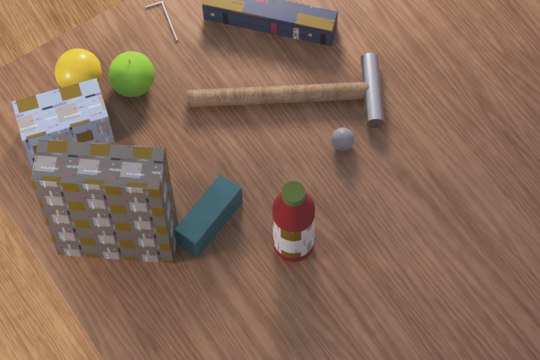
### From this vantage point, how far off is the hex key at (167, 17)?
~210 centimeters

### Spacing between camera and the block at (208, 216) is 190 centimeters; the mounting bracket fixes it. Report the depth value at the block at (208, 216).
190 centimeters

